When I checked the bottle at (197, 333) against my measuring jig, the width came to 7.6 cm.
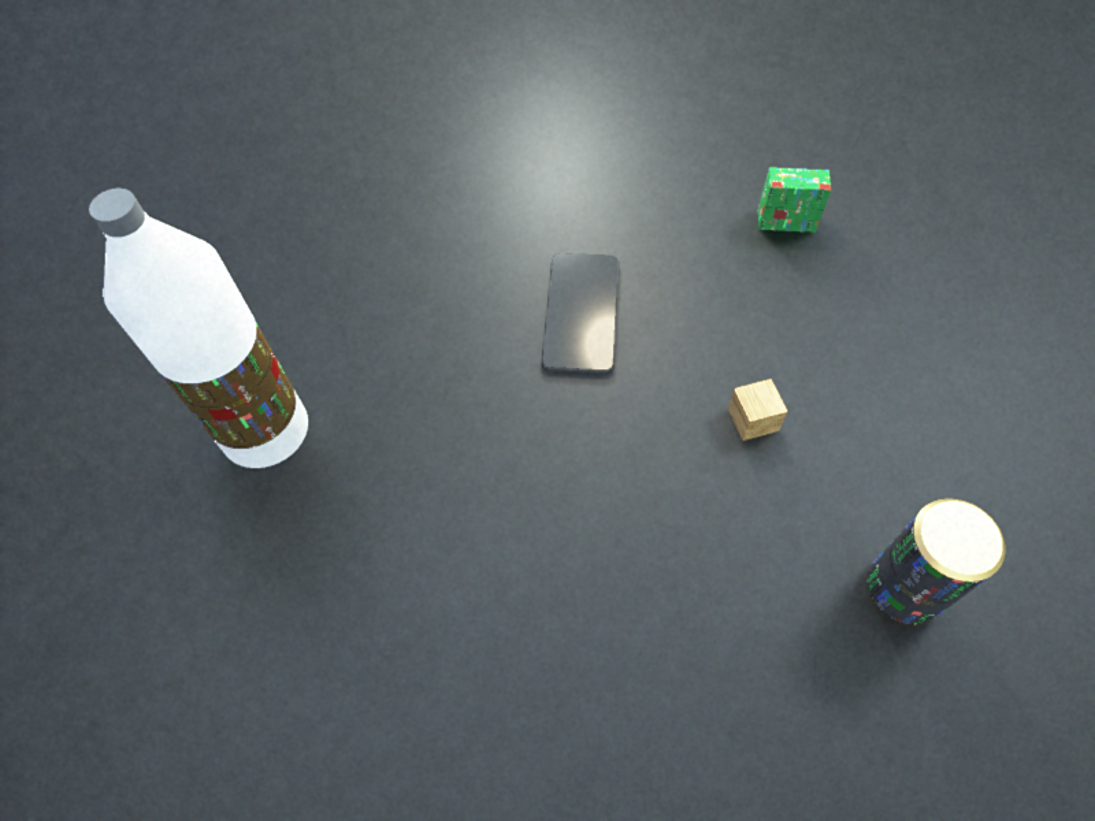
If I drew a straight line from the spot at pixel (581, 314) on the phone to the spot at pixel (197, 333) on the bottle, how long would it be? 34.5 cm
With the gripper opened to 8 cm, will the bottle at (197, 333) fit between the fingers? yep
